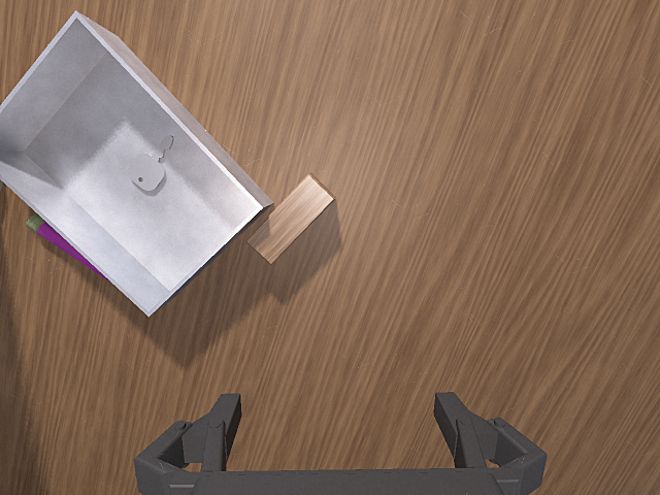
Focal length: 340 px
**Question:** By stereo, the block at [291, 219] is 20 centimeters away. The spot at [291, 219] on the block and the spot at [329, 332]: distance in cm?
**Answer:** 9 centimeters

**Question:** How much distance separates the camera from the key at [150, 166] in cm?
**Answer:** 21.3 centimeters

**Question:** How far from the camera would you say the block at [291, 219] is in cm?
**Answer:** 20 centimeters

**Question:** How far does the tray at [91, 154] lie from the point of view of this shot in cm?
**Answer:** 21.4 centimeters

